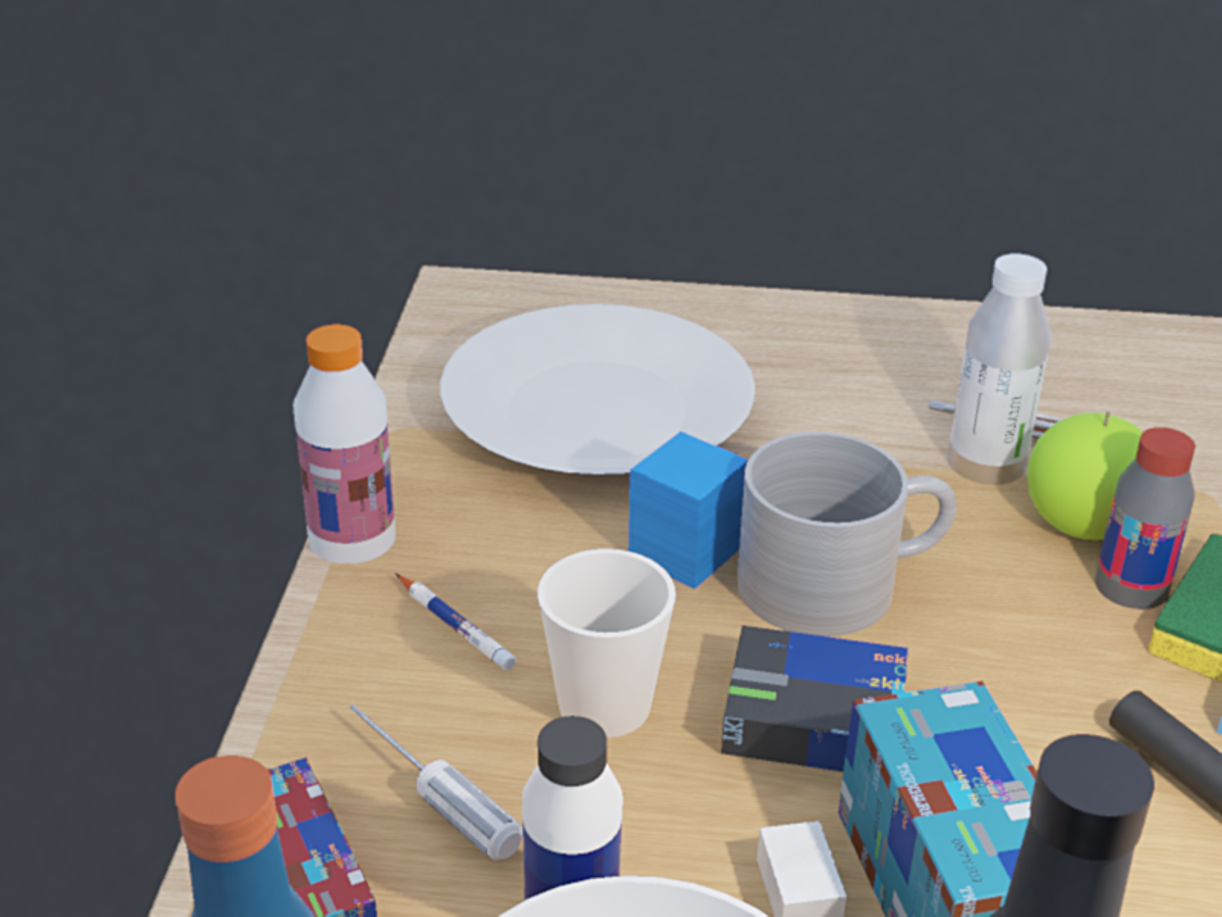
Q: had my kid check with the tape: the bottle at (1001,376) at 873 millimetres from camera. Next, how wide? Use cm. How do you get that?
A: Distance ≈ 87.3 cm (given)
Opposite edges: (963, 362), (1042, 377)
Size in the image = √((1042 − 963)² + (377 − 362)²) = 80 px
Focal length ≈ 1660 px
Real size = distance × size in the image ÷ focal length = 87.3 × 80 ÷ 1660 = 4.2 cm
